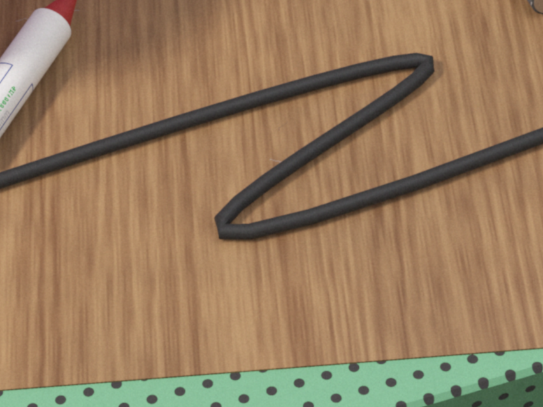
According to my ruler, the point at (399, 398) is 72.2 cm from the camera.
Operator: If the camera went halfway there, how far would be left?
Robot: 36.1 cm.
